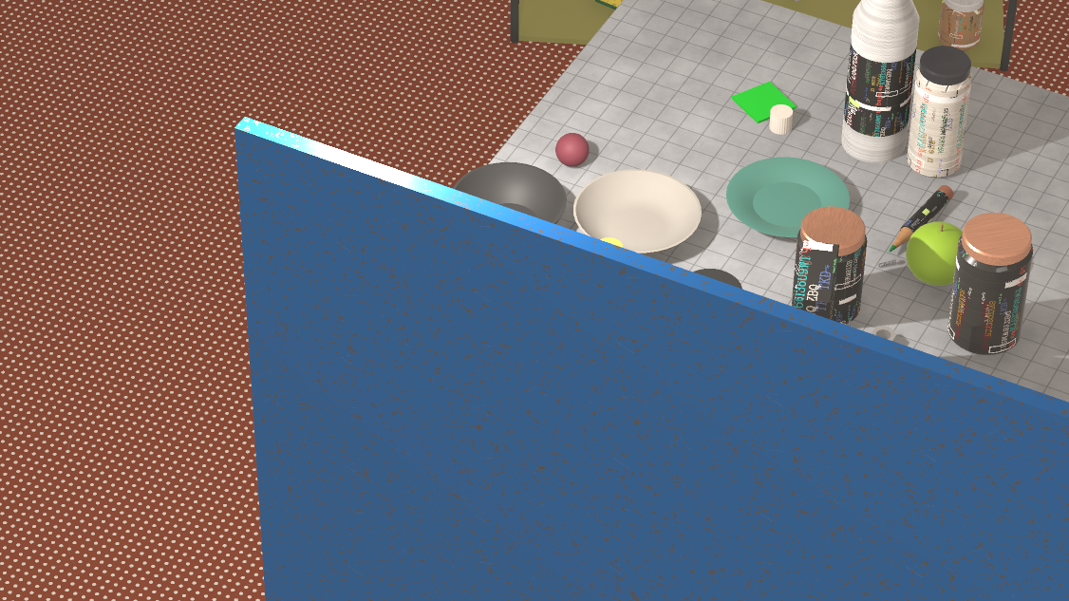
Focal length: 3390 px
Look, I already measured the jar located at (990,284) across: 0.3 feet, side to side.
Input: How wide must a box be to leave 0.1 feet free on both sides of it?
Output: 0.5 feet
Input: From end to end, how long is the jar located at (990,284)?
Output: ~0.6 feet
